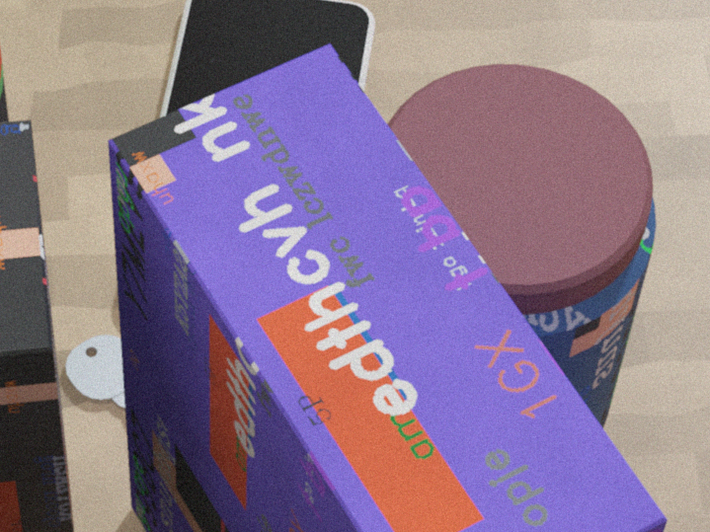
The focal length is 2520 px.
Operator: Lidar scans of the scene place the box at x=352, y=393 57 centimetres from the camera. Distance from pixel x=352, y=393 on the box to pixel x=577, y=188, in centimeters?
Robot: 14.5 cm
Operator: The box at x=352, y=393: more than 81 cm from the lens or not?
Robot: no
